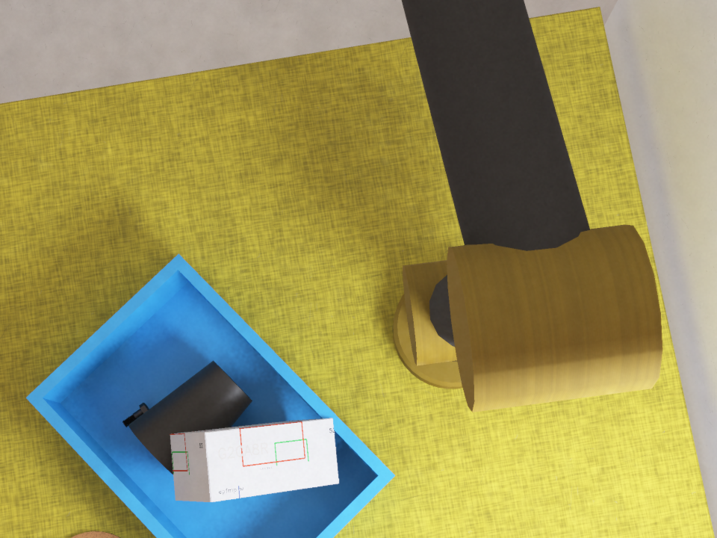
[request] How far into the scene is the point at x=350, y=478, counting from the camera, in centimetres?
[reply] 123.6 cm
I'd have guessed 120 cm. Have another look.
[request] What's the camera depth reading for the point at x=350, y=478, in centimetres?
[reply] 123.6 cm
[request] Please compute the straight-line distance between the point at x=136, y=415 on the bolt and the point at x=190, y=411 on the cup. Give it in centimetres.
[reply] 8.9 cm
